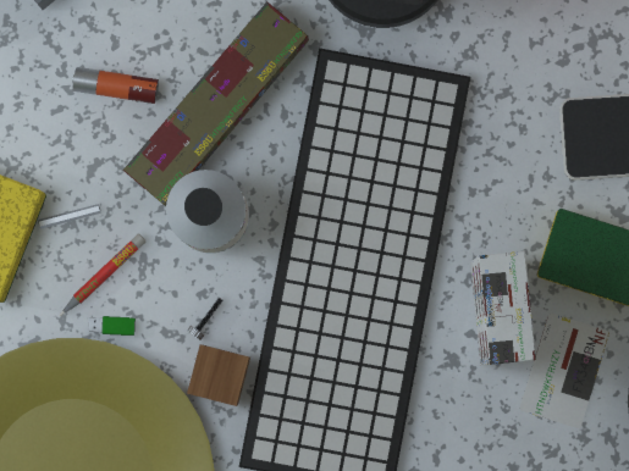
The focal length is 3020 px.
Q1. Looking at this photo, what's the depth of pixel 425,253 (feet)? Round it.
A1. ~8 ft

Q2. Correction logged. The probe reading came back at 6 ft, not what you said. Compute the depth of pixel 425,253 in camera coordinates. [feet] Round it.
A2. 6 ft

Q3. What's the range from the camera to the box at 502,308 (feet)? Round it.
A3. ~6 ft

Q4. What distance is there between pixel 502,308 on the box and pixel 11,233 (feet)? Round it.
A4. ~1 ft

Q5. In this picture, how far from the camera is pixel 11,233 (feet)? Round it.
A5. ~6 ft

